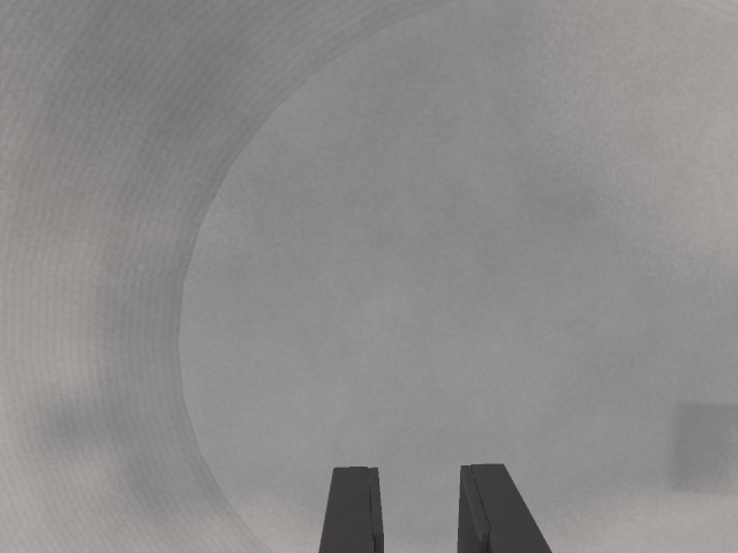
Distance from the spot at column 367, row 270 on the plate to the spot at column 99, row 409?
2.1 inches
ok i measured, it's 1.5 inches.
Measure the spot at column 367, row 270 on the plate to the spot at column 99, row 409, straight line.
1.5 inches
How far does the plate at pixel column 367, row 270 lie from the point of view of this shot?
3.4 inches
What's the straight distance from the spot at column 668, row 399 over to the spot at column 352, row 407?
1.7 inches
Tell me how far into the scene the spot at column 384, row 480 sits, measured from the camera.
3.8 inches
